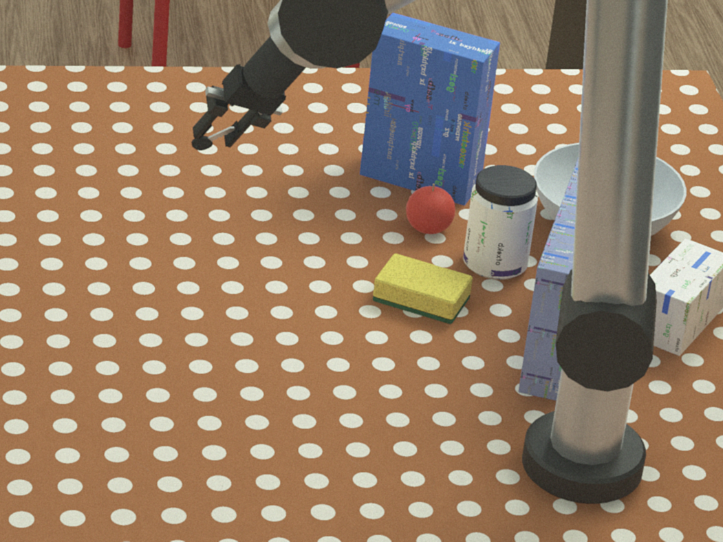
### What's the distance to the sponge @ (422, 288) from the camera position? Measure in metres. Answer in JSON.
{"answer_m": 3.05}

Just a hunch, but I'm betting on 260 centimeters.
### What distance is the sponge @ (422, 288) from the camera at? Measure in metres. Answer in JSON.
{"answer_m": 3.05}

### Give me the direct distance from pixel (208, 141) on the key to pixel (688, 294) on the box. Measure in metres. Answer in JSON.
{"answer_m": 0.66}

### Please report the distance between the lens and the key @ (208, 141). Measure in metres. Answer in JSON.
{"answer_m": 2.68}

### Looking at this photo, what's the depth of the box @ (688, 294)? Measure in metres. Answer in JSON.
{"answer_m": 3.02}

